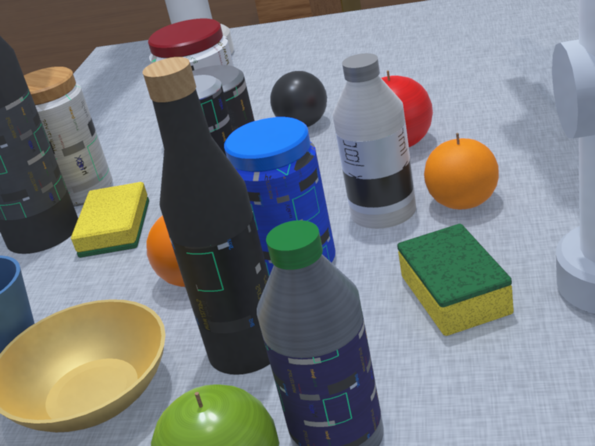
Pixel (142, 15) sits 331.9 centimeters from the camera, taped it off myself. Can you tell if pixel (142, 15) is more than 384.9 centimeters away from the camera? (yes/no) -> No
